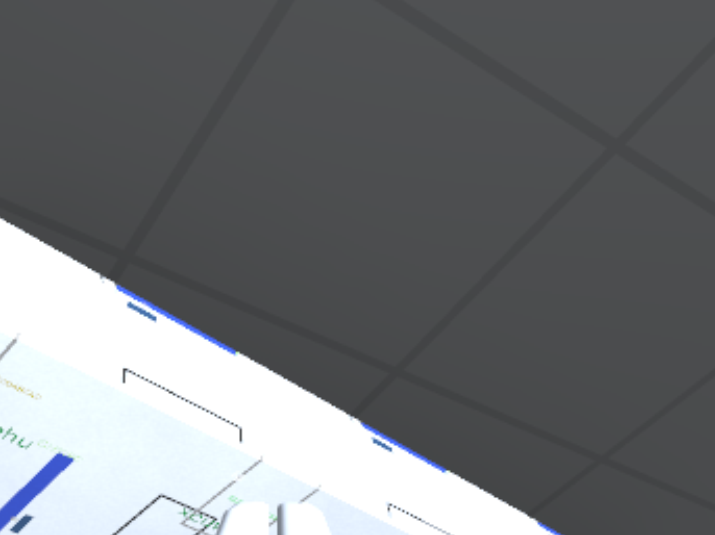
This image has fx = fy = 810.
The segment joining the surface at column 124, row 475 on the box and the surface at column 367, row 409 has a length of 0.054 m.
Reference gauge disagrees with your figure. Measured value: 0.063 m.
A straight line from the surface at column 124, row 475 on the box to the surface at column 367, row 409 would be 0.063 m long.
